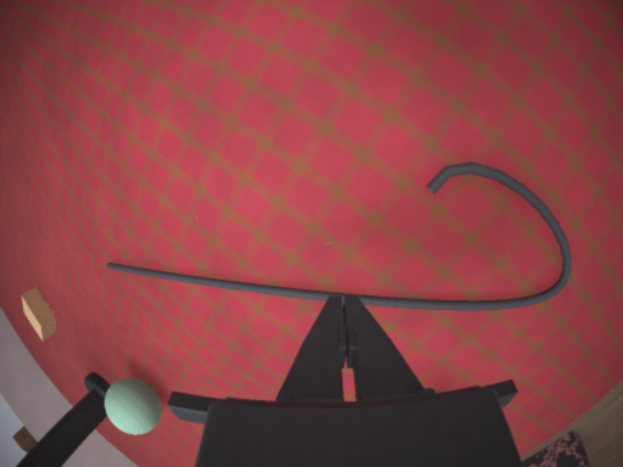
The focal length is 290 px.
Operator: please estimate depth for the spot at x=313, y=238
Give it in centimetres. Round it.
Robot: 15 cm
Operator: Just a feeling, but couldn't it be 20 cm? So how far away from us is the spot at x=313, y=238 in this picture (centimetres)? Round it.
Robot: 15 cm
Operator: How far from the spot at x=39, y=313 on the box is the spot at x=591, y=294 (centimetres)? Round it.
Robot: 62 cm
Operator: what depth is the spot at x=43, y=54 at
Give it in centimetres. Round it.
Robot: 17 cm
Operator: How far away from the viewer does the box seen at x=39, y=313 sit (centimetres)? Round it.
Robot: 29 cm
